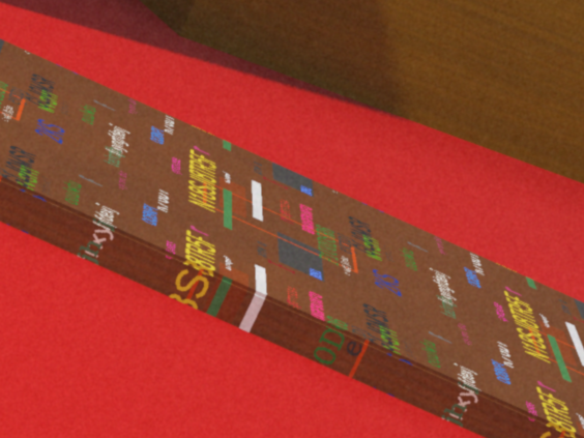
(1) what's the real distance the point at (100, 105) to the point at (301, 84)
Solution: 25.3 centimeters.
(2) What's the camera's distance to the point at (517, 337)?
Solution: 88.2 centimeters.
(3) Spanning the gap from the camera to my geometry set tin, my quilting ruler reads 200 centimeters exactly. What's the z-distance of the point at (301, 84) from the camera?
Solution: 116.8 centimeters.
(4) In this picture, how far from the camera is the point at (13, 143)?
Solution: 82.9 centimeters.
